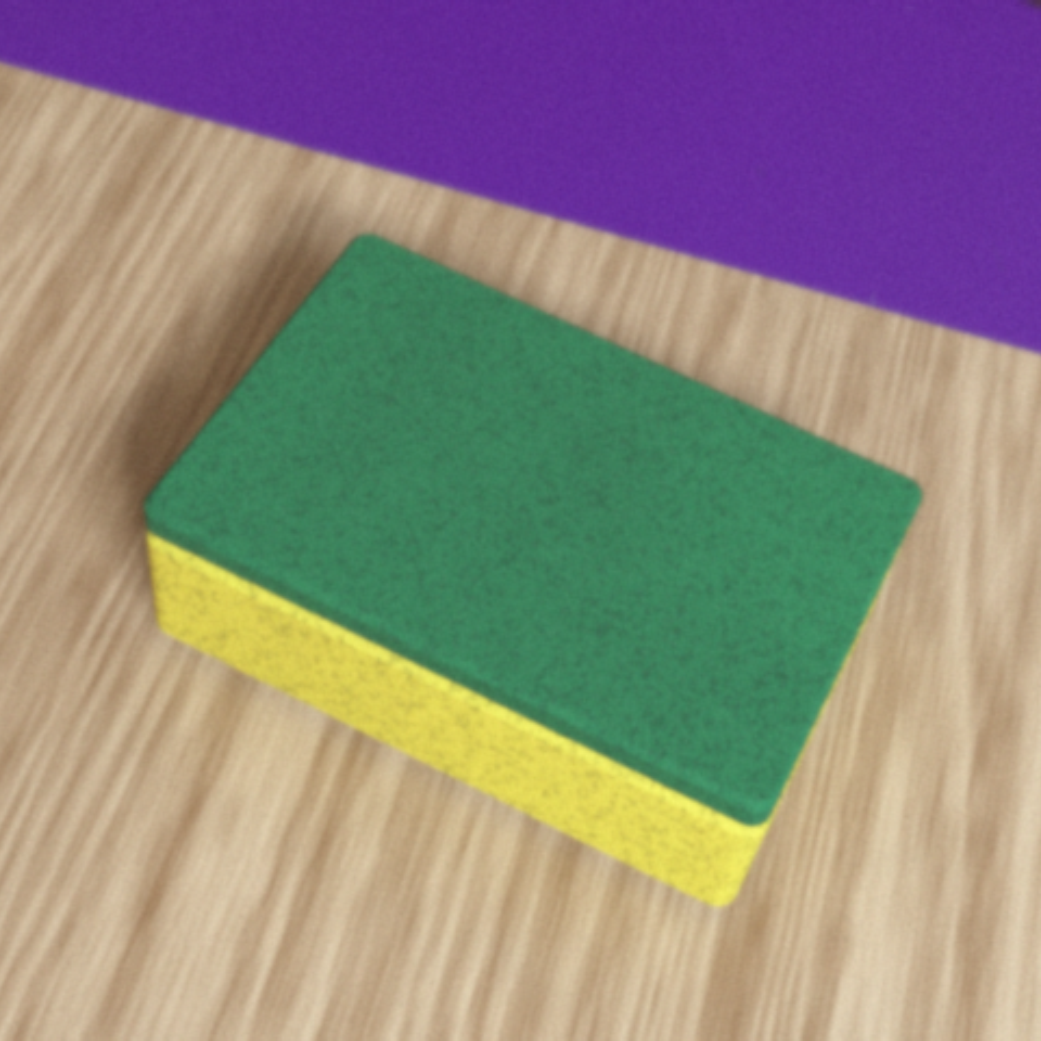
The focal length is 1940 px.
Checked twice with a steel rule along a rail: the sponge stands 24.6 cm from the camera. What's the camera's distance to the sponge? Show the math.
Distance = 24.6 cm (as stated)
No estimate is needed, so the answer is 24.6 cm.
